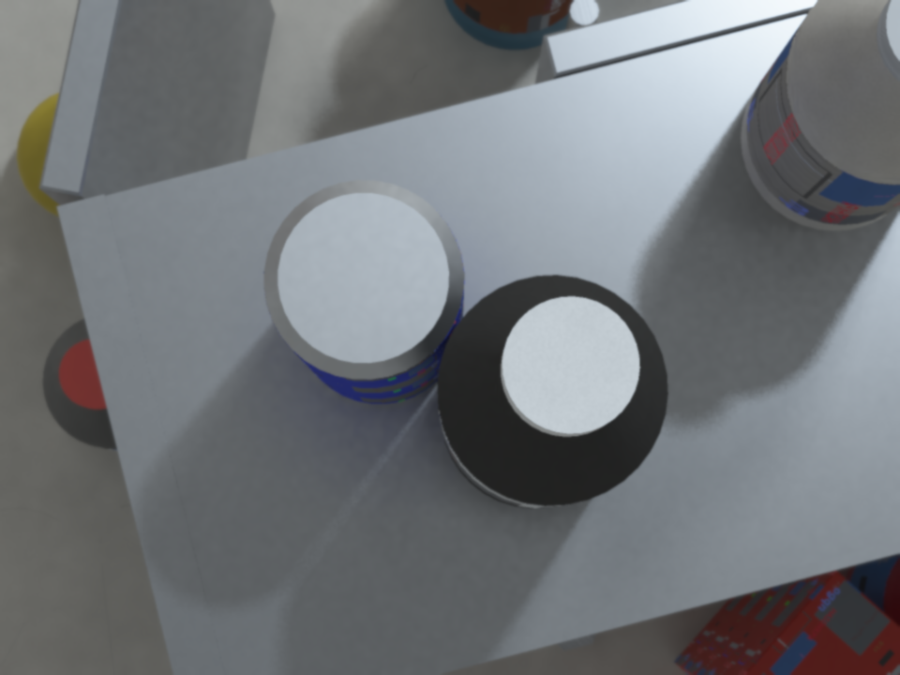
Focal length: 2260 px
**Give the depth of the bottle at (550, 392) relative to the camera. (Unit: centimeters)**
About 49.4 cm

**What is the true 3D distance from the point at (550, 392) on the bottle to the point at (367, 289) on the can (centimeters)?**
About 11.1 cm

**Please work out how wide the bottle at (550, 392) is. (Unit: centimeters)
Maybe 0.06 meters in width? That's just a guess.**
About 5.9 cm

